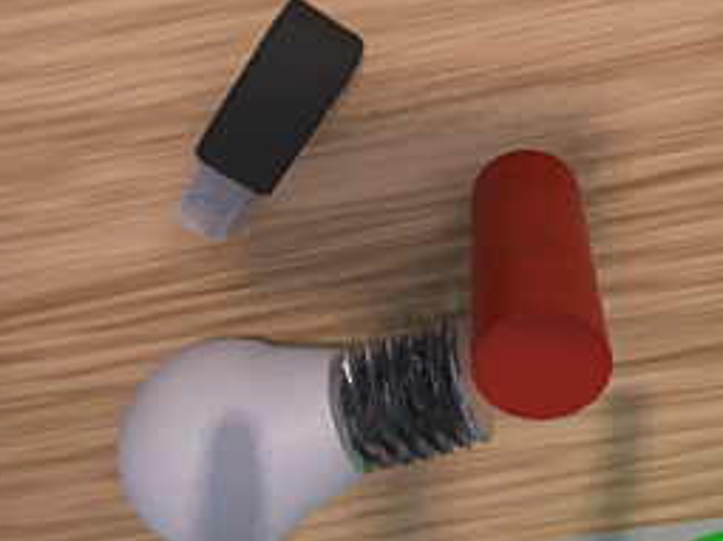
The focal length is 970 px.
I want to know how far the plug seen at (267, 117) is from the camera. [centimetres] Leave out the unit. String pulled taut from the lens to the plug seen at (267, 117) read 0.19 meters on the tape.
19

